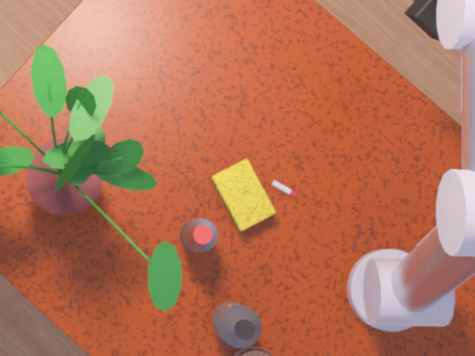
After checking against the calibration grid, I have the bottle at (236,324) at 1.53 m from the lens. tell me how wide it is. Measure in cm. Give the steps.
Distance ≈ 153.0 cm (from the question)
Opposite edges: (223, 339), (250, 308)
Size in the image = sqrt((250 - 223)^2 + (339 - 308)^2) = 41 px
Focal length ≈ 920 px
Real size = distance * size in the image / focal length = 153.0 * 41 / 920 = 6.8 cm
